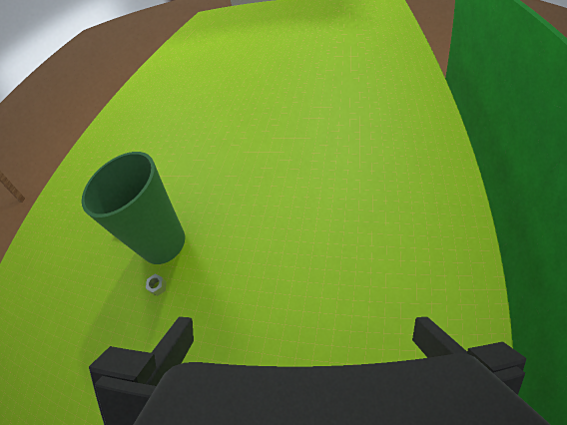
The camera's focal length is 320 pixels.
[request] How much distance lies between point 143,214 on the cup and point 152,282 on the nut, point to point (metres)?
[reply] approx. 0.075 meters
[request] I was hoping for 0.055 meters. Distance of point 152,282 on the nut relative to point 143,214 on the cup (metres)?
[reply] approx. 0.075 meters
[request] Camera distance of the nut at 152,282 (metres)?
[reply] approx. 0.265 meters
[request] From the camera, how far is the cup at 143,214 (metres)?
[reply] approx. 0.223 meters
